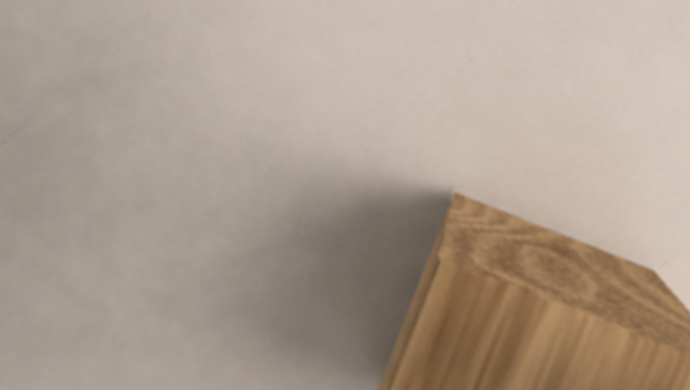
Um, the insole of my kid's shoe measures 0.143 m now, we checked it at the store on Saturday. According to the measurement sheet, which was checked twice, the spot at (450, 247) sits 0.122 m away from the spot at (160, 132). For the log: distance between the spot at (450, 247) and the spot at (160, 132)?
0.122 m
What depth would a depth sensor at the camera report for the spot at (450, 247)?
0.137 m
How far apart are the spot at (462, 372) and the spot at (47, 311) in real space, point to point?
0.166 m
